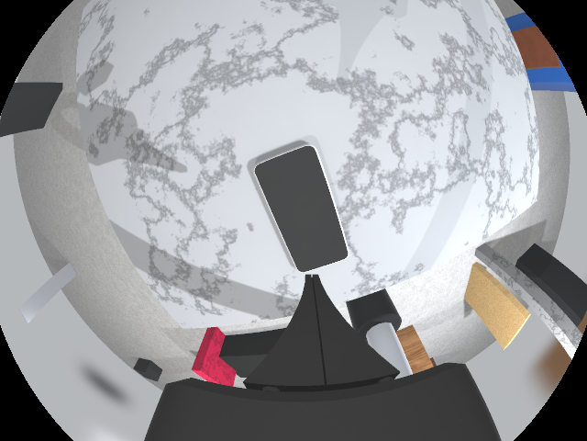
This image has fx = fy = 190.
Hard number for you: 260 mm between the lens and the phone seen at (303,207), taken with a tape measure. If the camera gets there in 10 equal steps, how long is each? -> 26 mm
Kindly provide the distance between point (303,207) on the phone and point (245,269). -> 146 mm
